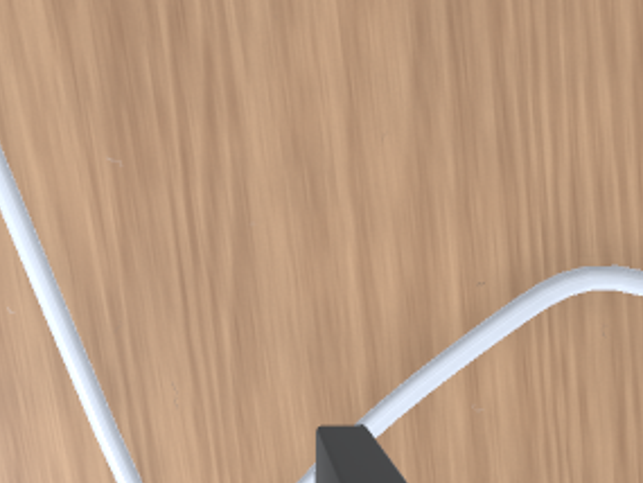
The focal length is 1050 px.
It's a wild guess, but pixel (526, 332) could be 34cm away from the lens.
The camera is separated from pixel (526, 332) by 30cm.
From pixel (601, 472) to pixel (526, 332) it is 5cm.
